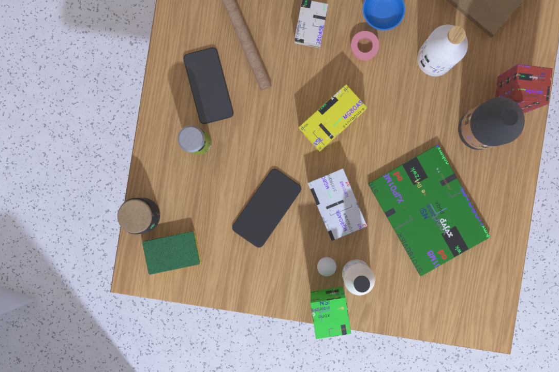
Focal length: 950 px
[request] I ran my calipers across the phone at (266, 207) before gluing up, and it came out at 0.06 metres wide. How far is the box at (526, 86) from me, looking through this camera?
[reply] 1.42 metres.
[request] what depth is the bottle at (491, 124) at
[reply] 1.37 metres from the camera.
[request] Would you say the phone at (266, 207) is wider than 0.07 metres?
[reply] no
